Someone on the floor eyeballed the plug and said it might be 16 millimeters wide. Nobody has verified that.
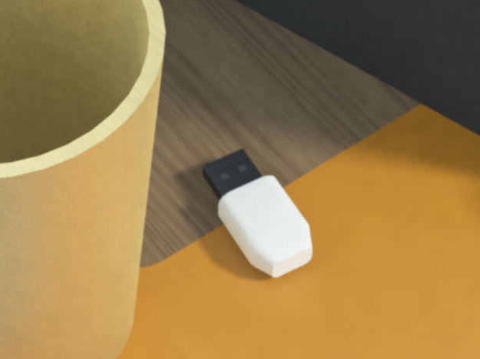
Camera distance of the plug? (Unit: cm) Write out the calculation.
Real size ~ 1.7 cm
Opposite edges: (229, 231), (285, 193)
Size in pixels = sqrt((285 - 229)**2 + (231 - 193)**2) = 68 px
Focal length ~ 1420 px
Depth = focal length * real size / size in pixels = 1420 * 1.7 / 68 = 35.5 cm
